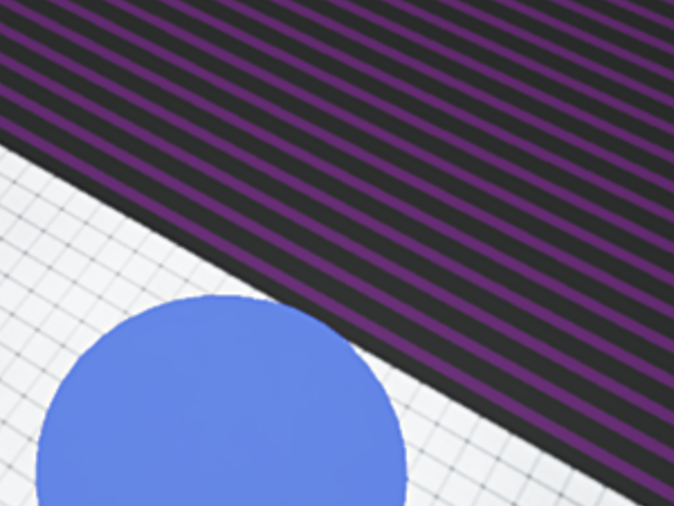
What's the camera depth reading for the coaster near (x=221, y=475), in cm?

About 30.6 cm from the camera.

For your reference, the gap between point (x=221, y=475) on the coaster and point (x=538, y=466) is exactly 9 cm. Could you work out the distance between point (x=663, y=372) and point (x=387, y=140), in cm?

Straight line: 40 cm.

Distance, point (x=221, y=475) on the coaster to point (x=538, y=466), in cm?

I'll go with the given 9 cm.

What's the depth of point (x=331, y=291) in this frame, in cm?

122.2 cm from the camera.

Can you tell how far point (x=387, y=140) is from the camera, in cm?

That's 132.8 cm.

